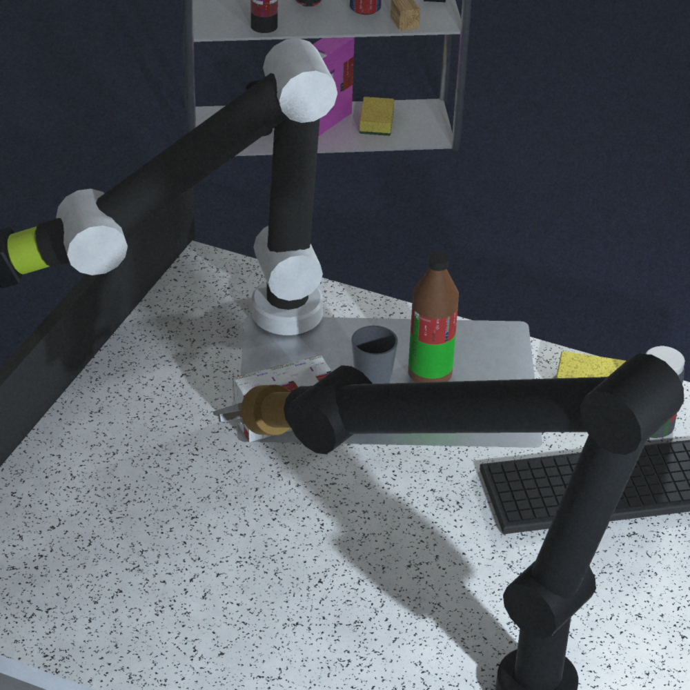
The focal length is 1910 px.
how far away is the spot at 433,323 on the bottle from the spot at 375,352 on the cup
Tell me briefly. About 0.1 m.
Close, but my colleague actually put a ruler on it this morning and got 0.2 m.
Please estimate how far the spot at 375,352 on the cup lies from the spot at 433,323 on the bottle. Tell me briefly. 0.2 m
